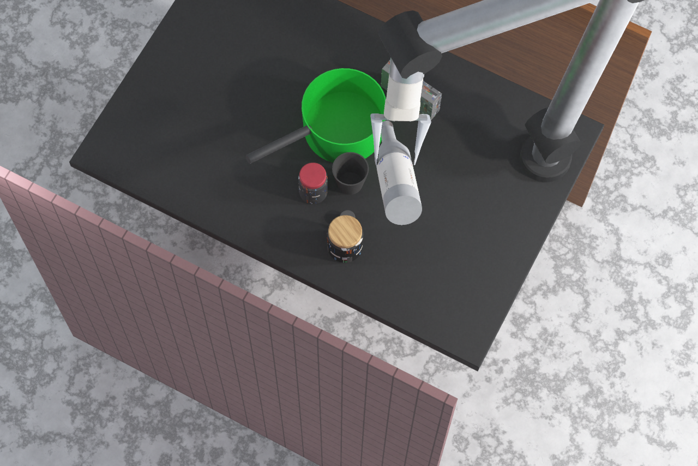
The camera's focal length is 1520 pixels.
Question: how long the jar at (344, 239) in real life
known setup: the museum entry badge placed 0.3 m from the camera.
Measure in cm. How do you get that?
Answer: Distance from the camera ≈ 348.5 cm
Opposite edges: (345, 215), (345, 262)
Apparent size = 262 − 215 = 47 px
True size = distance from the camera × apparent size / focal length = 348.5 × 47 / 1520 = 10.8 cm
